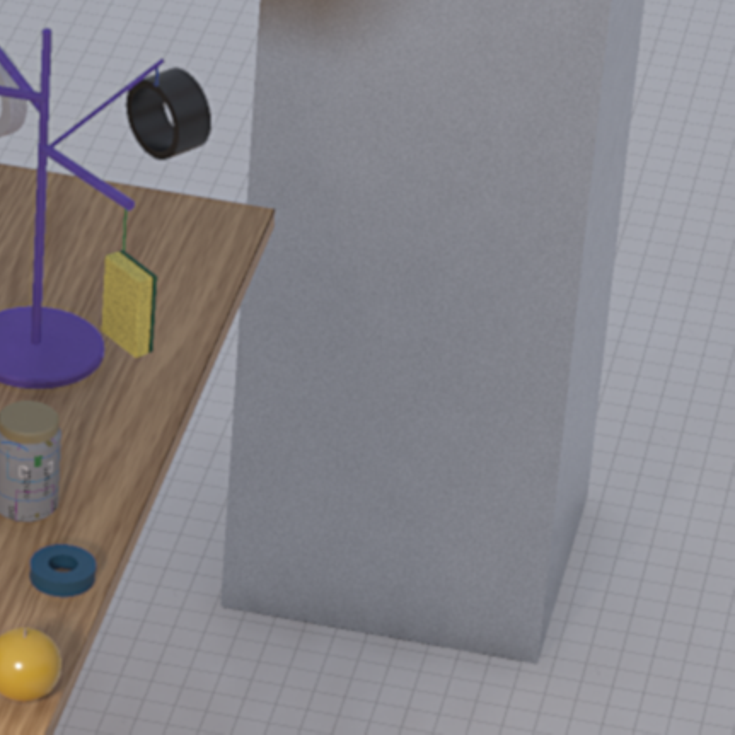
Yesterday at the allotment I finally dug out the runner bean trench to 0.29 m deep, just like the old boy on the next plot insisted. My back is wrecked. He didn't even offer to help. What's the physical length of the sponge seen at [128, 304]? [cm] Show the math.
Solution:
Depth ≈ 517.1 cm
Edge pixels: (127, 350), (131, 256)
Apparent span = √((131 - 127)² + (350 - 256)²) = 94 px
Focal length ≈ 4710 px
Real span = depth × apparent span / focal length = 517.1 × 94 / 4710 = 10.3 cm
